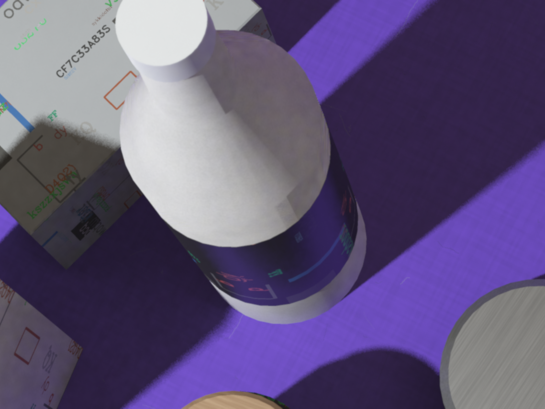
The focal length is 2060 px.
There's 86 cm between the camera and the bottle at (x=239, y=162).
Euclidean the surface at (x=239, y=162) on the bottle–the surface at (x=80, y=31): 23.7 cm
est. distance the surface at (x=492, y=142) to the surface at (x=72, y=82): 22.7 cm
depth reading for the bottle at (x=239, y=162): 86 cm
